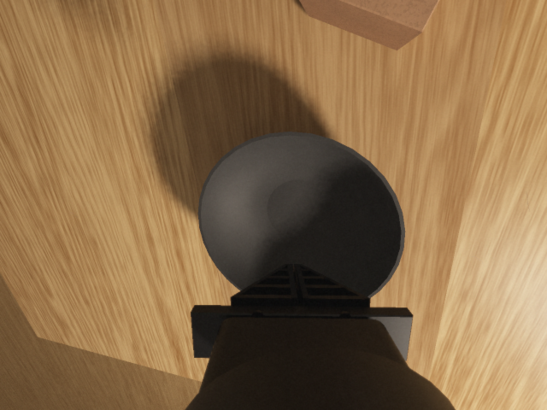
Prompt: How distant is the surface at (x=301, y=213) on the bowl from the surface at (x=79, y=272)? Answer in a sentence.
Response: Measured in 3D, the distance from the surface at (x=301, y=213) on the bowl to the surface at (x=79, y=272) is 16.2 inches.

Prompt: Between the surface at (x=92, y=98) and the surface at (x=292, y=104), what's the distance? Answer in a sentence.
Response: Going straight from the surface at (x=92, y=98) to the surface at (x=292, y=104) covers 9.2 inches.

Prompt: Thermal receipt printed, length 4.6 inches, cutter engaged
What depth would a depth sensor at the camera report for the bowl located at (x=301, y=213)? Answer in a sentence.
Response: The z-distance from the camera to the bowl located at (x=301, y=213) is 11.2 inches.

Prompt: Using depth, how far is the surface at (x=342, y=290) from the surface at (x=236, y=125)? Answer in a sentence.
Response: As the crow flies, the surface at (x=342, y=290) to the surface at (x=236, y=125) is 8.1 inches.

